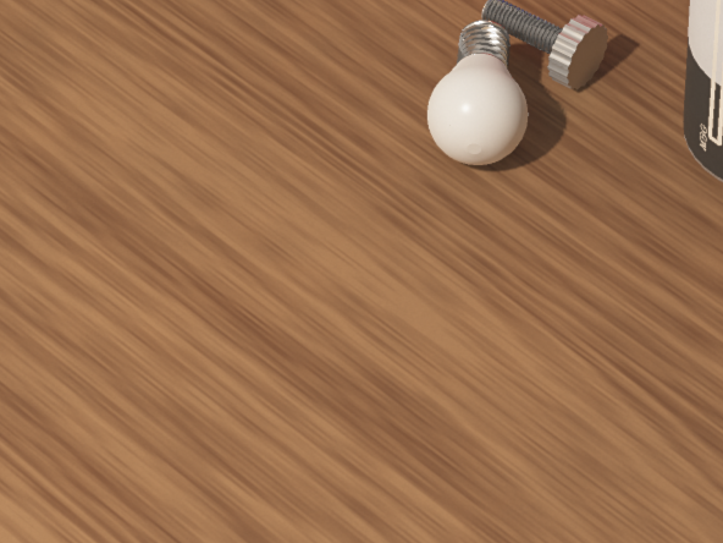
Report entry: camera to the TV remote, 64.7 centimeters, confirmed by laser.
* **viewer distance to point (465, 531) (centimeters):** 107.9
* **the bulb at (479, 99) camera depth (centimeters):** 115.3
